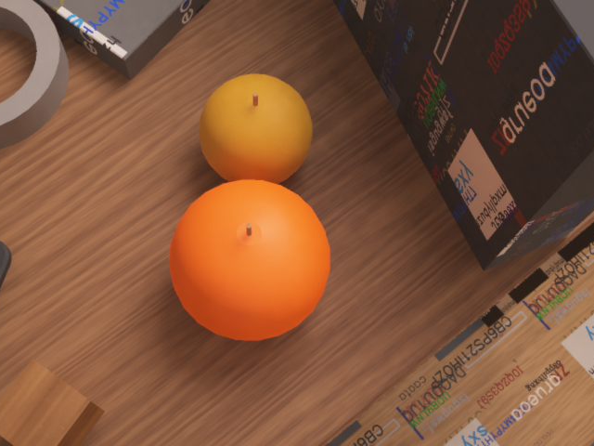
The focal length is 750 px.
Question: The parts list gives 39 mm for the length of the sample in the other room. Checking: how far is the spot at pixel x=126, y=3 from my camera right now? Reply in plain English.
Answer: The spot at pixel x=126, y=3 has a depth from the camera of 456 mm.

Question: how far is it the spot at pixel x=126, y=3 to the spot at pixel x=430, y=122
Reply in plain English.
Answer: The Euclidean distance from the spot at pixel x=126, y=3 to the spot at pixel x=430, y=122 measures 199 mm.

